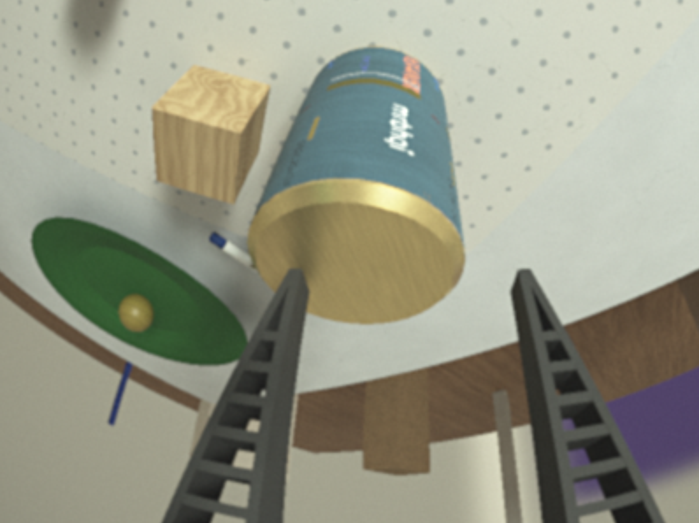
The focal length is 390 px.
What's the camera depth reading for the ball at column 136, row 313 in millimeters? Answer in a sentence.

Seen from the camera, the ball at column 136, row 313 lies at a depth of 367 mm.

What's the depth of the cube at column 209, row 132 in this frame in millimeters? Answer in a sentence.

The depth at the cube at column 209, row 132 is 166 mm.

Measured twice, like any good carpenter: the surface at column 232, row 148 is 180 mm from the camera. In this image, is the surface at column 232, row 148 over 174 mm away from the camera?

Yes

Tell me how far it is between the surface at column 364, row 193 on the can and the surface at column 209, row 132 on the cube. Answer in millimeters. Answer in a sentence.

A string stretched from the surface at column 364, row 193 on the can to the surface at column 209, row 132 on the cube would measure 106 mm.

